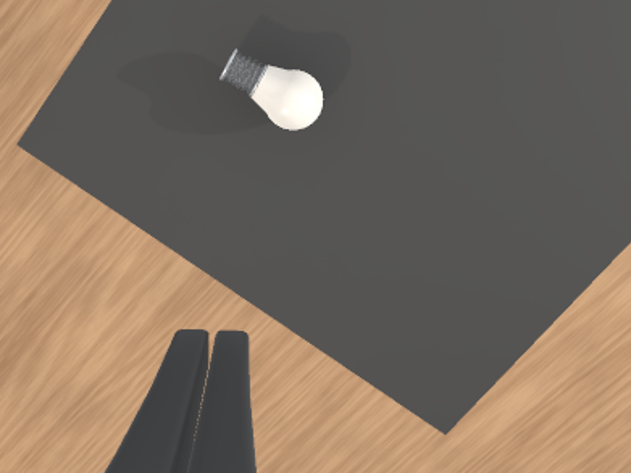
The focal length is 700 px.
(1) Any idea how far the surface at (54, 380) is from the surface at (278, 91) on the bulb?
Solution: About 21 cm, straight-line.
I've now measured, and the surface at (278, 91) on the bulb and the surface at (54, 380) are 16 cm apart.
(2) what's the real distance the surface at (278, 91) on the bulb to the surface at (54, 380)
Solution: 16 cm
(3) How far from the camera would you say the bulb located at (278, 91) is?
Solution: It's 23.9 cm away.
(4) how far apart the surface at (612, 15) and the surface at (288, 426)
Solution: Straight line: 21 cm.
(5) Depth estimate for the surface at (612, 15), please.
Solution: That's 25.3 cm.
